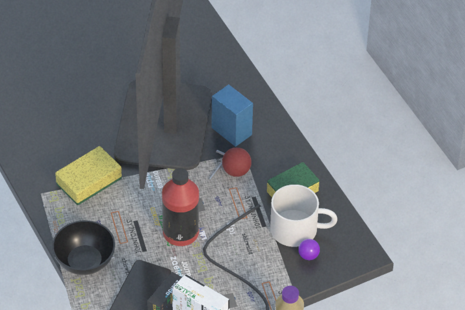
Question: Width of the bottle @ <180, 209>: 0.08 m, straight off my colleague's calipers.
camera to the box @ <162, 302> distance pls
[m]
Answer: 4.16

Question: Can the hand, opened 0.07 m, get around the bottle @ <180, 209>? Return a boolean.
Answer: false

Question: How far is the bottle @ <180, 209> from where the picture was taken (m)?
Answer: 4.26

